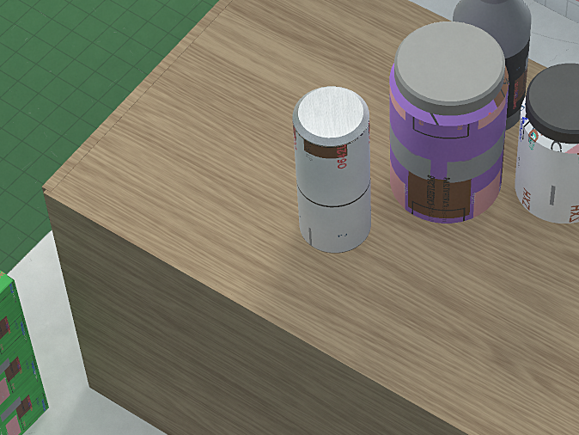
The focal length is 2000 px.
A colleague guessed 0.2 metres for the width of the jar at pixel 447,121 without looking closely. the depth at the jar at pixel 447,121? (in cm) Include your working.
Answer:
True size ≈ 8.1 cm
Edges: (390, 122), (505, 122)
Size in the image = 505 - 390 = 115 px
Depth = focal length × true size / size in the image = 2000 × 8.1 / 115 = 140.9 cm
